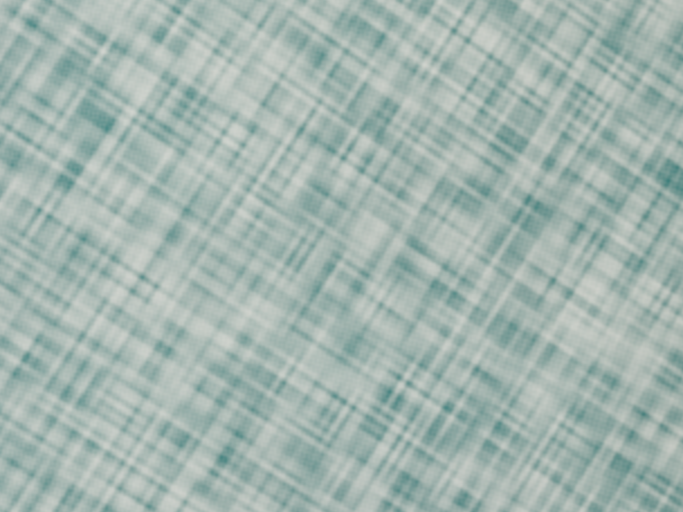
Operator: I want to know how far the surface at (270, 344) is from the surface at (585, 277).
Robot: about 4.3 cm
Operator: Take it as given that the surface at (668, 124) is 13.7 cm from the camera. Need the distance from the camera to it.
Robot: 13.7 cm
